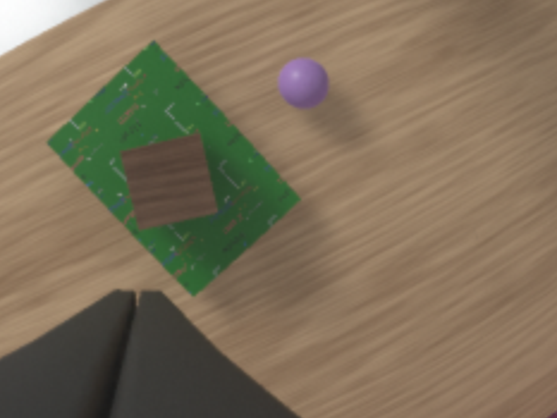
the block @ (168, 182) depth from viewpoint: 34.5 cm.
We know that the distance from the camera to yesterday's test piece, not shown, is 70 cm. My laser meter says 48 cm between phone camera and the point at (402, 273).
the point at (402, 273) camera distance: 48 cm.
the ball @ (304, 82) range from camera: 39.6 cm.
